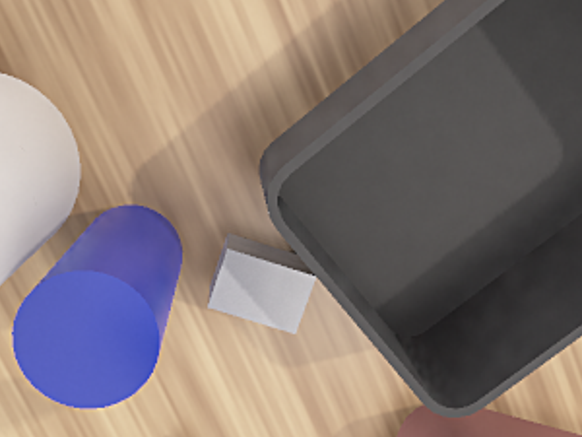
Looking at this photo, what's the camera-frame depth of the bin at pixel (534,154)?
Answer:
Around 9.8 in.
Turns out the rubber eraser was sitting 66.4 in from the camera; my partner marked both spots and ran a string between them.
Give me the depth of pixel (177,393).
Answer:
Around 10.3 in.
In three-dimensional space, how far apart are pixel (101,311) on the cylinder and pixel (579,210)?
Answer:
Around 6.9 in.
